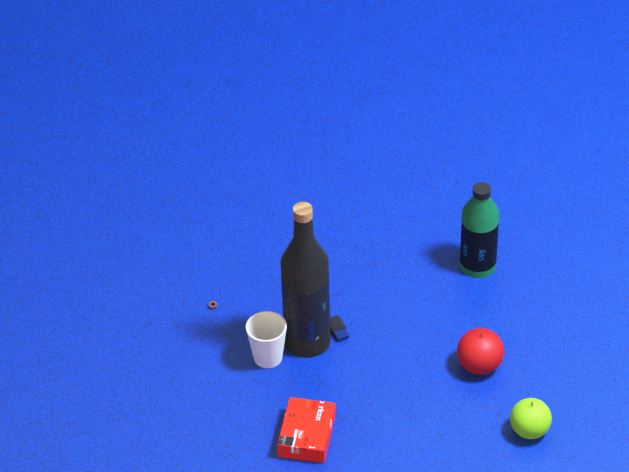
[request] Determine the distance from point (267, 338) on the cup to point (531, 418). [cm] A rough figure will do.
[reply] Approximately 46 cm.
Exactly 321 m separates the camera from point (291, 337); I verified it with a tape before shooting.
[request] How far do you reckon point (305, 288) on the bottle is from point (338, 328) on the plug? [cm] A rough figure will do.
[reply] About 17 cm.
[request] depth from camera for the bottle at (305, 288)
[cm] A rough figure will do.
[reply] The depth is 312 cm.
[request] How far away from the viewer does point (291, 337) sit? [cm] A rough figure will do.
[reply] About 321 cm, going by the photo. Is 321 m a typo?
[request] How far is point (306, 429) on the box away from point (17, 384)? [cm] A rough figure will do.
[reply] 49 cm
